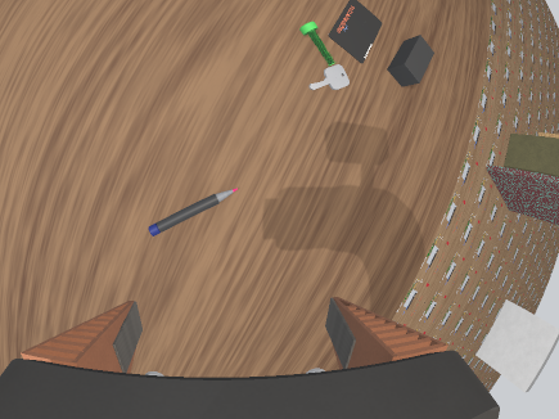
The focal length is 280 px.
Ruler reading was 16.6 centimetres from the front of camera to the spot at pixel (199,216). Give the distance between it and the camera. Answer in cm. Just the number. 16.6
